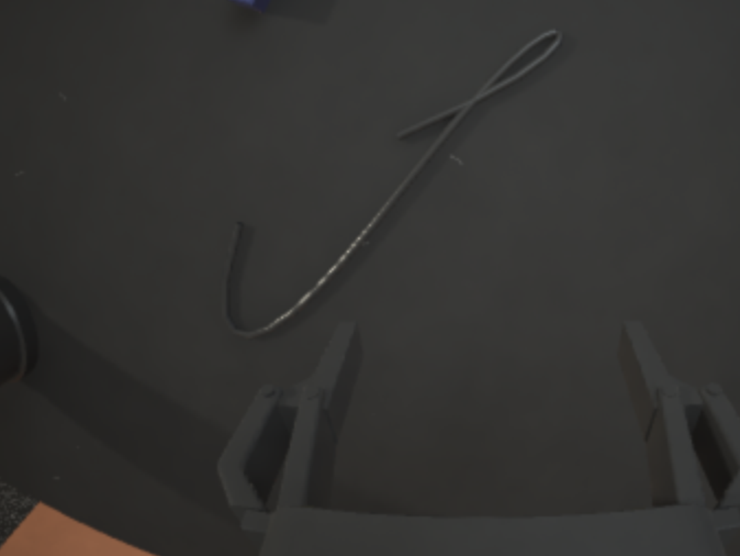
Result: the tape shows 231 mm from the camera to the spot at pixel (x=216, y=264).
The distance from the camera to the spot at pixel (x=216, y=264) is 231 mm.
